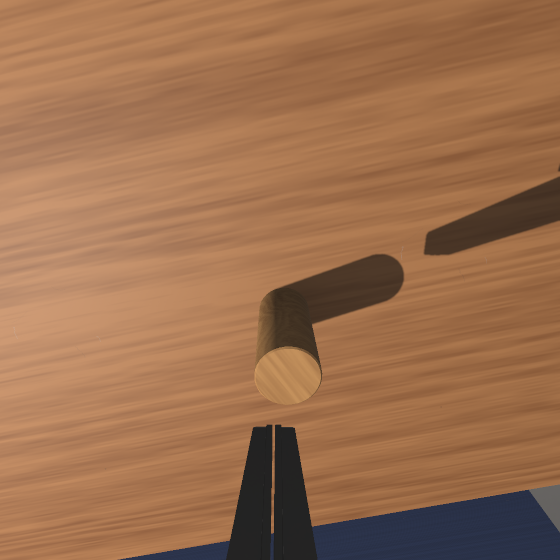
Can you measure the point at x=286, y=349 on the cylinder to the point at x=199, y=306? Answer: 8.3 cm.
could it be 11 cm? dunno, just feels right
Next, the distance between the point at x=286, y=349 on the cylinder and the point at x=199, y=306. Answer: 8.3 cm.
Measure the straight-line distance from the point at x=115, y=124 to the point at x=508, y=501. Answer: 74.5 cm.
